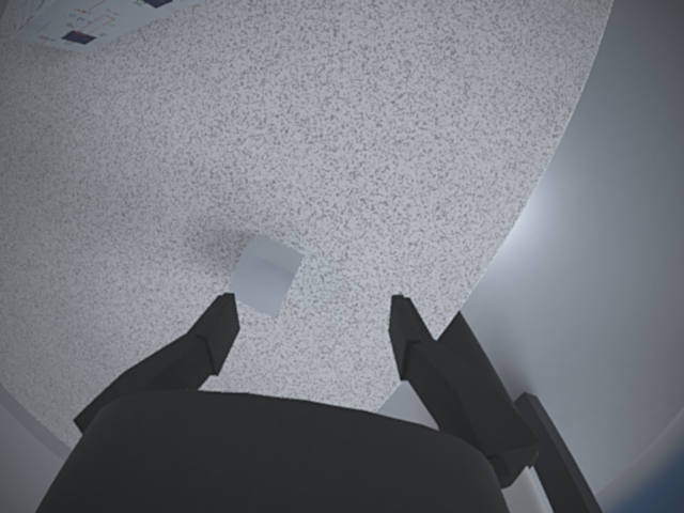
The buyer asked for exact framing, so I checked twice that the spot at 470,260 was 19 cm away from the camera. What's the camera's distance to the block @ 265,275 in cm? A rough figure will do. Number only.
16
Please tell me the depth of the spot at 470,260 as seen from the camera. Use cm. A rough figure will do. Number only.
19
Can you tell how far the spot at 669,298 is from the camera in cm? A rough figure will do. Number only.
127
